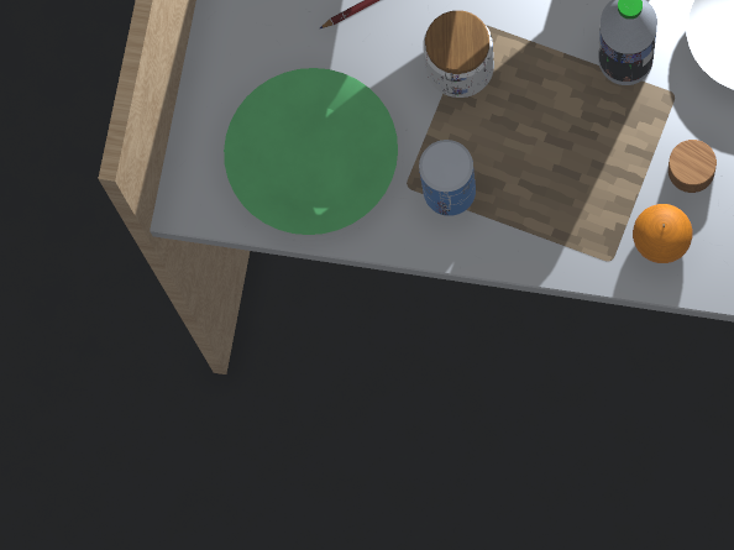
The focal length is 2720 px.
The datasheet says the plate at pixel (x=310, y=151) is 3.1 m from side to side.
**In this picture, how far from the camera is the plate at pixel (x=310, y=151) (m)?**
about 3.44 m

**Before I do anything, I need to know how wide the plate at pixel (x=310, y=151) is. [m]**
Roughly 0.22 m. The 3.1 m figure must have the wrong number or unit.

